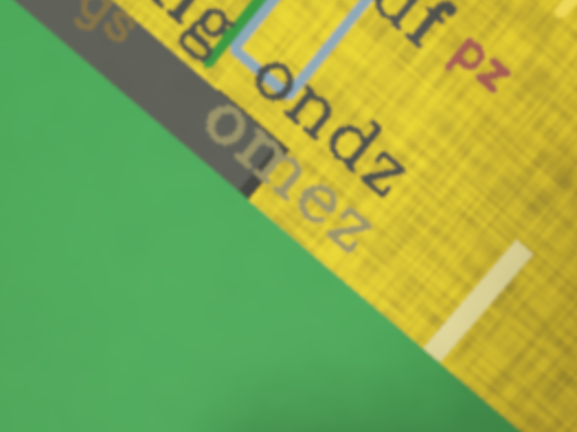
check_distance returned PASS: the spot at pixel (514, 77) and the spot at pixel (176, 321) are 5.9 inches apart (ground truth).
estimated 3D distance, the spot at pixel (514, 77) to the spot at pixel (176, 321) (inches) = 5.9
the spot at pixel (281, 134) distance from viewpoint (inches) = 8
